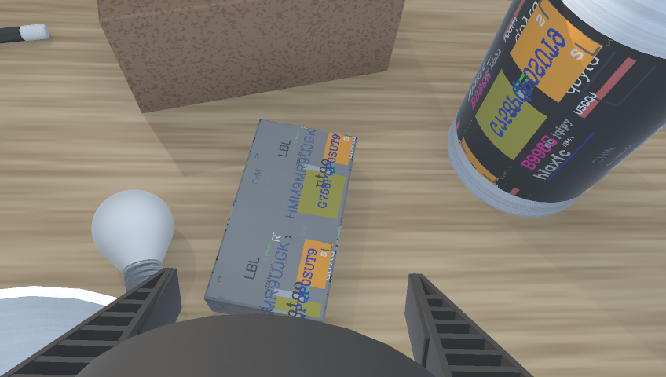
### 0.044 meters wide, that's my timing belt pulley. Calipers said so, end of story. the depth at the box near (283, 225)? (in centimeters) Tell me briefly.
Along the camera's viewing axis, the box near (283, 225) is 17.9cm out.

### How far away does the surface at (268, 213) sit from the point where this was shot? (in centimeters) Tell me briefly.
The distance between the lens and the surface at (268, 213) is 18.1cm.

